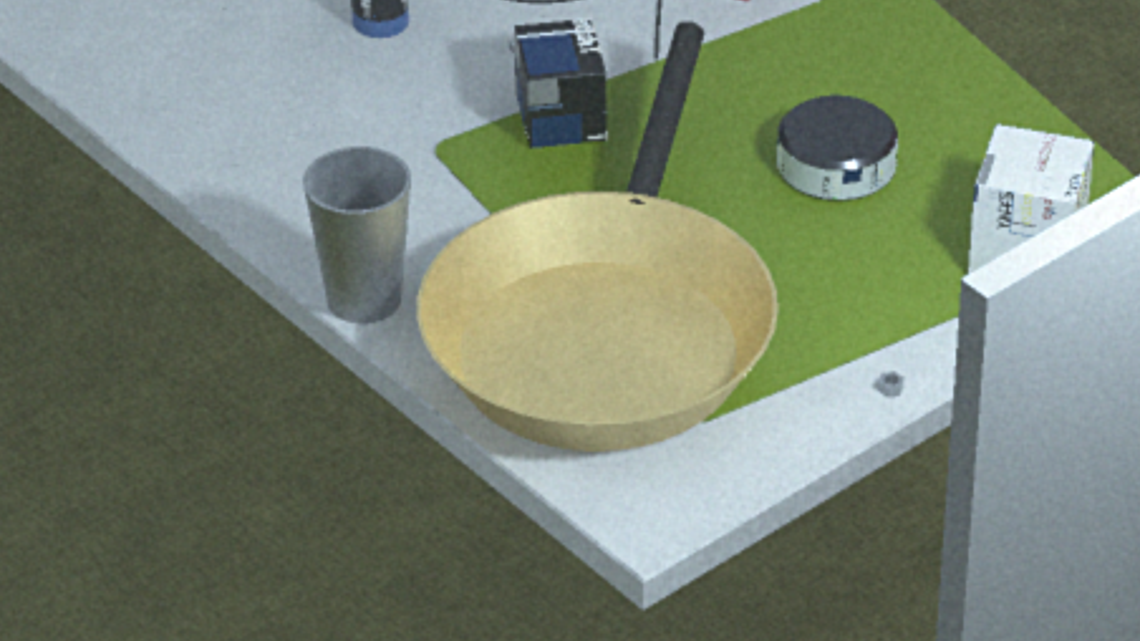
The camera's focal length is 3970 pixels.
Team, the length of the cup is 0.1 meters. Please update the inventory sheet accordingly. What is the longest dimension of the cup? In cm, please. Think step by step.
Physical size: about 10.0 cm (as stated)
So the length is 10.0 cm.
